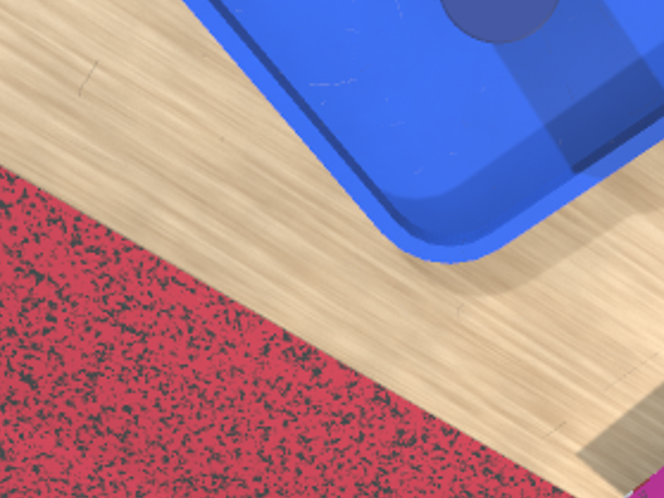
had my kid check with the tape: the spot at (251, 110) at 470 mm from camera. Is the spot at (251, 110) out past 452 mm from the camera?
Yes
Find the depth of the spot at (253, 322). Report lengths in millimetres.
1503 mm
